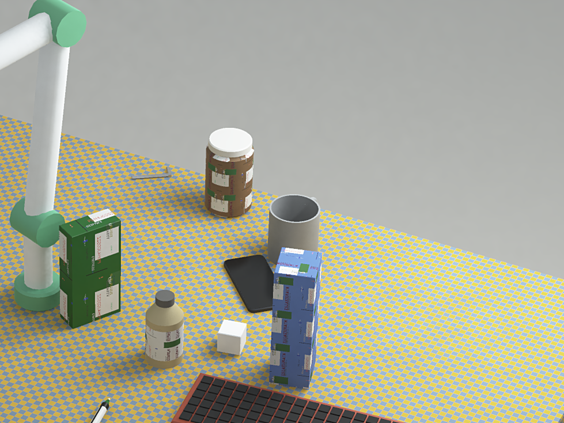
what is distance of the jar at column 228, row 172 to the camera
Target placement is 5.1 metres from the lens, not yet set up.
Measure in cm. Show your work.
Physical size ≈ 15.2 cm
Edges: (227, 217), (230, 128)
Apparent size = √((230 - 227)² + (217 - 128)²) = 89 px
Focal length ≈ 2470 px
Depth = focal length · physical size / apparent size = 2470 · 15.2 / 89 = 421.8 cm
